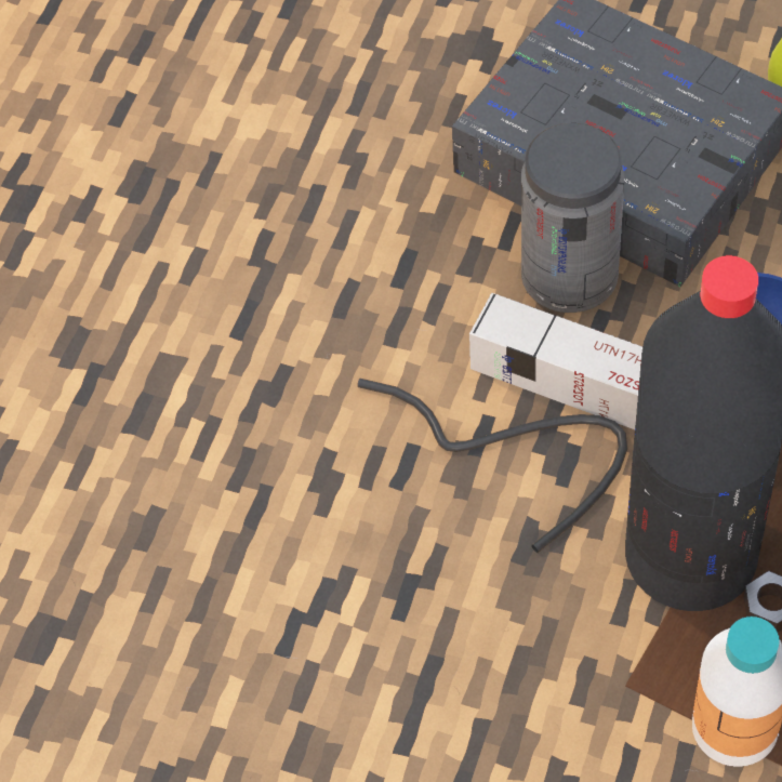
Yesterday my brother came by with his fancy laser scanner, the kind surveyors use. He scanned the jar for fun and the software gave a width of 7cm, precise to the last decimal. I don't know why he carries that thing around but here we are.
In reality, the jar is 7cm wide.
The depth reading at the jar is 145cm.
